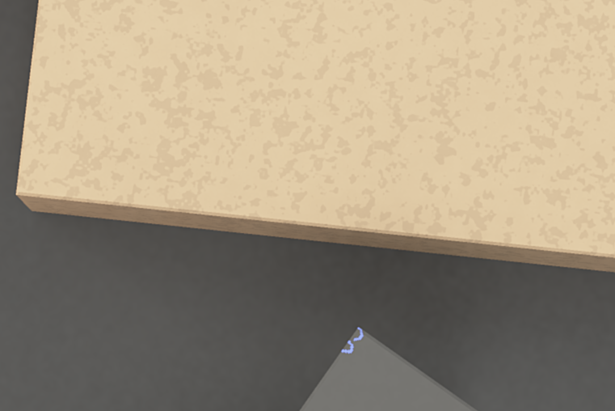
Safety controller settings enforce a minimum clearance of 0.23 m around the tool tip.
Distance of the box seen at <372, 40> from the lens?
0.95 m

